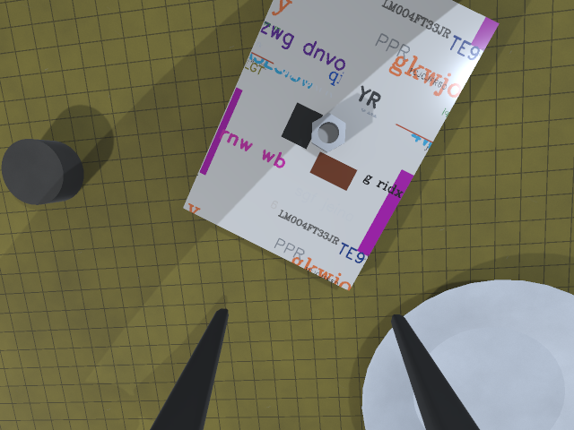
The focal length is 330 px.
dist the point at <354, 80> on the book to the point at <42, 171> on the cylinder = 27 cm
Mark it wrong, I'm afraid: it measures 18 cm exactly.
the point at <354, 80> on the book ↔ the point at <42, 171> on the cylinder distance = 18 cm
